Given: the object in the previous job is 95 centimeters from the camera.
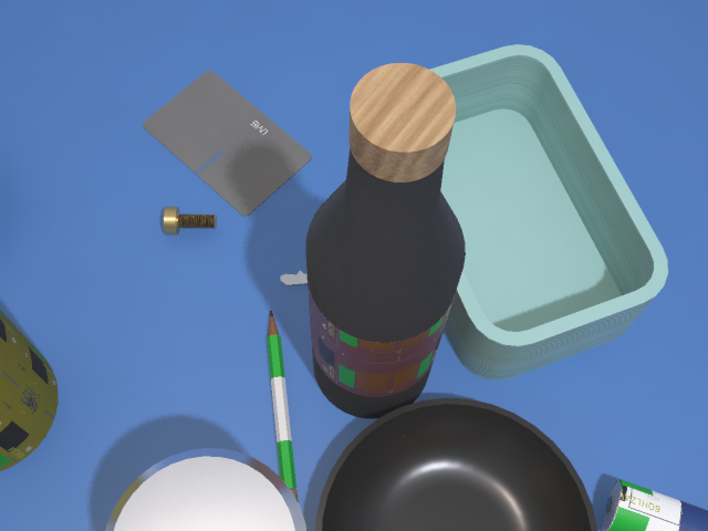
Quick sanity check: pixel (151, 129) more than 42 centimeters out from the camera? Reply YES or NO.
YES.
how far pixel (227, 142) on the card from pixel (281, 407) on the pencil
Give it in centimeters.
16 centimeters.
